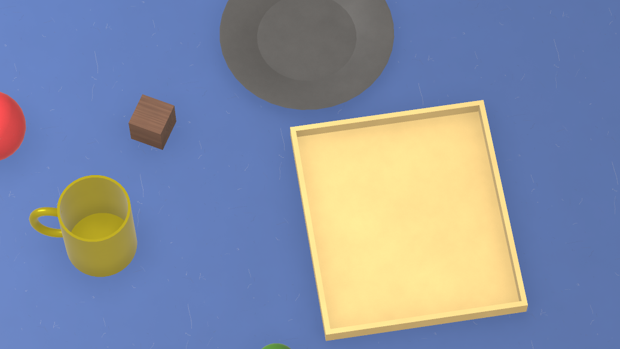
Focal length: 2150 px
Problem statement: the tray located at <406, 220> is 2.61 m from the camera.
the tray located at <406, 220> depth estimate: 2.61 m
